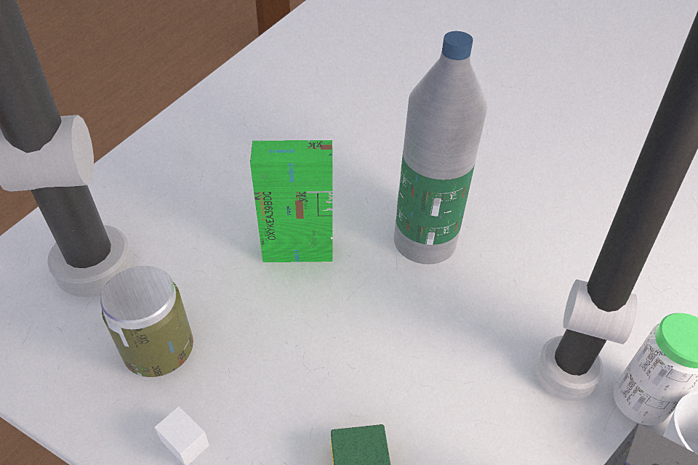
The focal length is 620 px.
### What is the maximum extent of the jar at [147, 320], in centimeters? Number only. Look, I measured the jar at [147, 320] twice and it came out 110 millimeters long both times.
11

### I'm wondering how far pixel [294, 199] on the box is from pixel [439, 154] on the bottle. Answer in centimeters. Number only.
15.5

